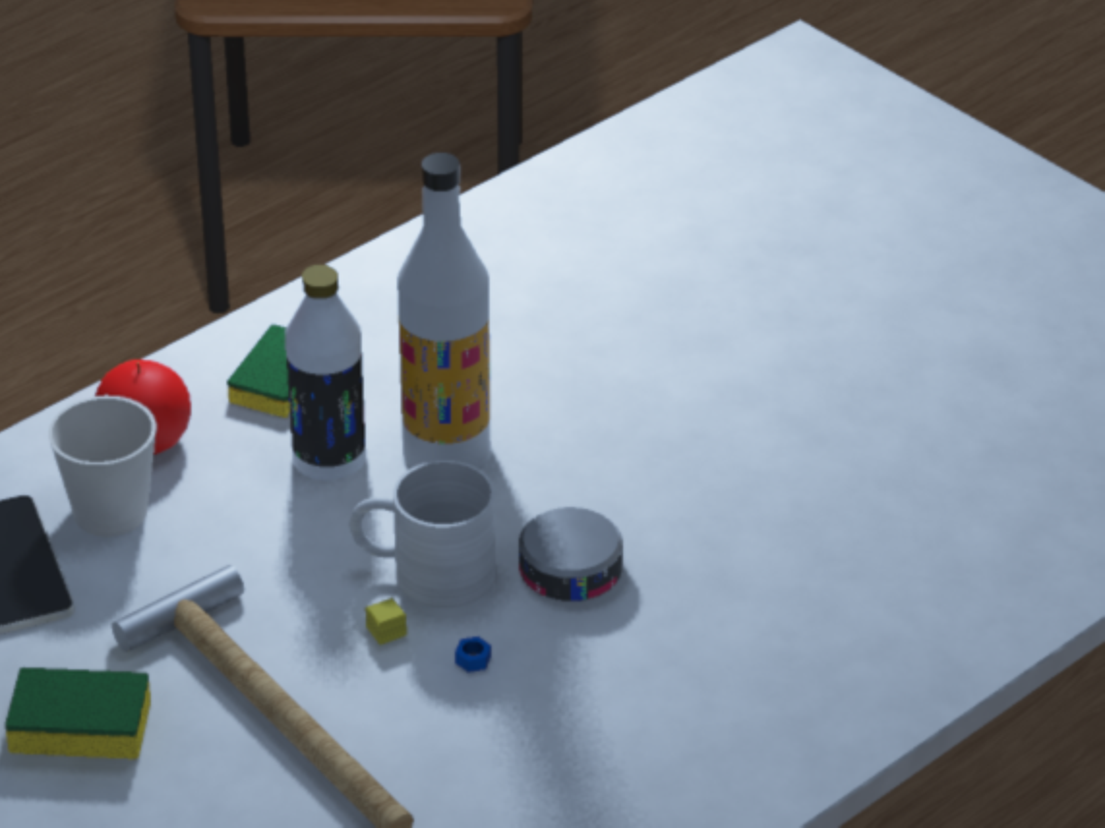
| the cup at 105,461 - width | 0.08 metres |
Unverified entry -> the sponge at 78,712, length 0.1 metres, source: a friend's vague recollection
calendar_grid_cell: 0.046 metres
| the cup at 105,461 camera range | 2.77 metres |
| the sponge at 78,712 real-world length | 0.11 metres |
